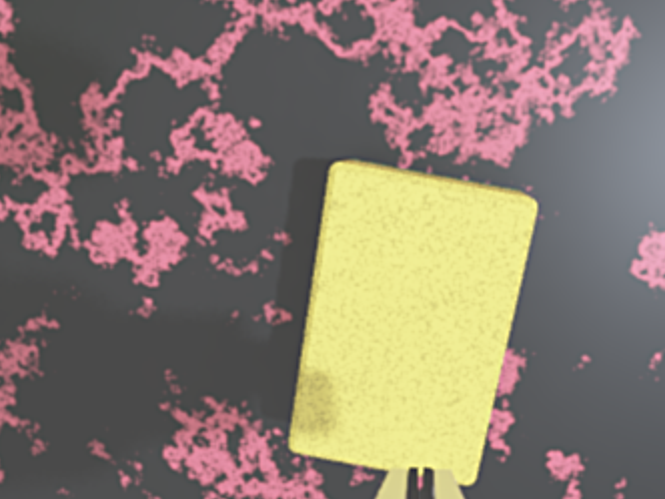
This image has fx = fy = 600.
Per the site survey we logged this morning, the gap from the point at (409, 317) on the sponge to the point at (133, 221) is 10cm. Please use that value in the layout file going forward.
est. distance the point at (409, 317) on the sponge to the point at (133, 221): 10cm
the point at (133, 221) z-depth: 20.9cm
